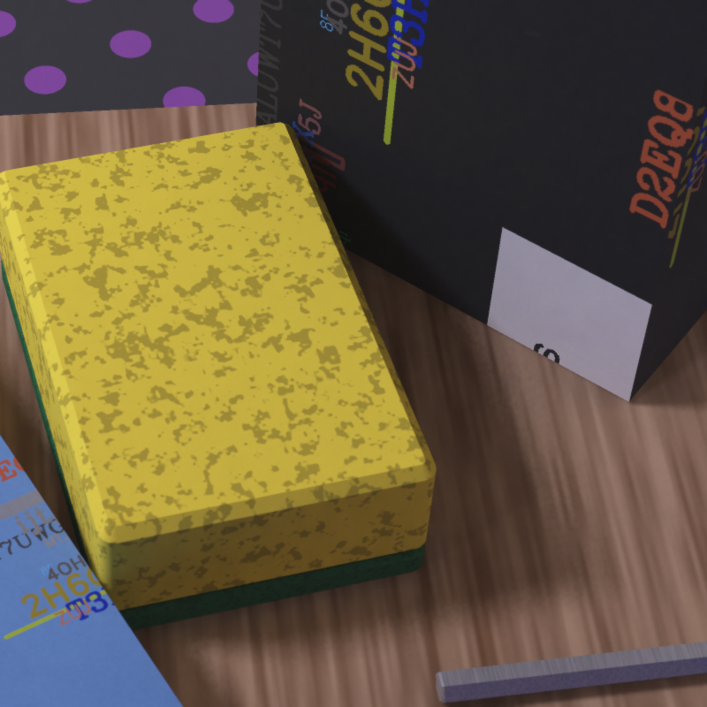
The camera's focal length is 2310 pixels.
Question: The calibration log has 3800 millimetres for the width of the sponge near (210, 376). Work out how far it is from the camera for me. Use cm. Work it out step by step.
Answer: 3800 millimetres can't be right, so I'll go by the picture.
True span ≈ 6.3 cm
Edges: (43, 418), (375, 324)
Span in pixels = sqrt((375 - 43)^2 + (418 - 324)^2) = 345 px
Distance = focal length * true span / span in pixels = 2310 * 6.3 / 345 = 42.2 cm
